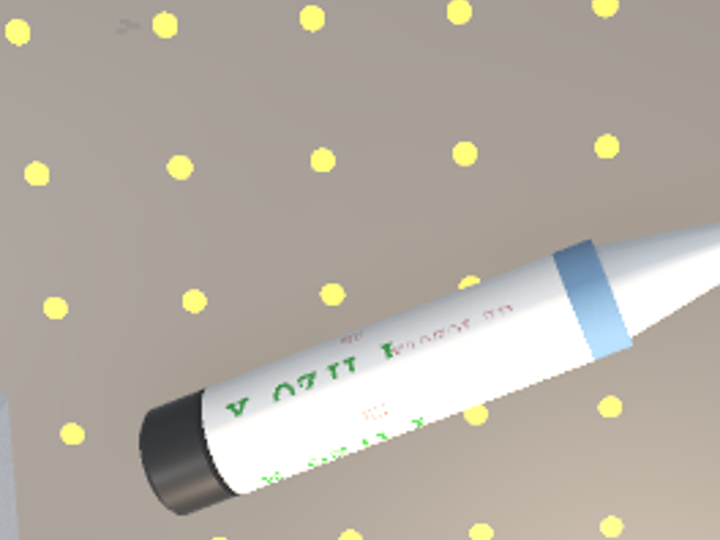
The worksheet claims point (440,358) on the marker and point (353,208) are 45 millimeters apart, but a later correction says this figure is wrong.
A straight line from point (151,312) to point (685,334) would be 77 millimeters long.
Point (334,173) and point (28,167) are 42 millimeters apart.
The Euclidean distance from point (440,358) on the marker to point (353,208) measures 25 millimeters.
